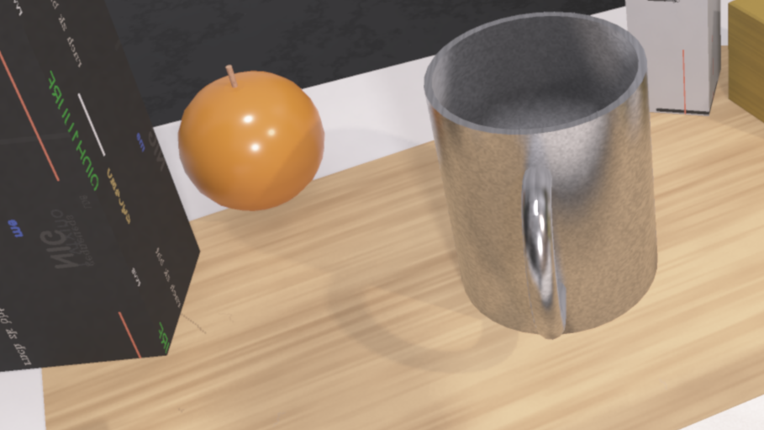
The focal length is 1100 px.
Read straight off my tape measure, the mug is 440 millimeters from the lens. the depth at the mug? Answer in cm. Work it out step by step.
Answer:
Depth ≈ 44.0 cm, as given
No estimate is needed, so the answer is 44.0 cm.
